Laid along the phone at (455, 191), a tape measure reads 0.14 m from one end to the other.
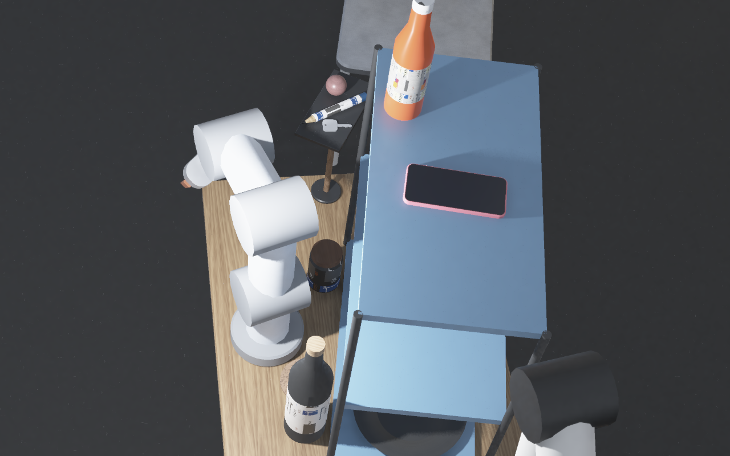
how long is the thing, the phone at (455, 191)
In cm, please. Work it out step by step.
Real size ≈ 14.0 cm (from the question)
So the length is 14.0 cm.
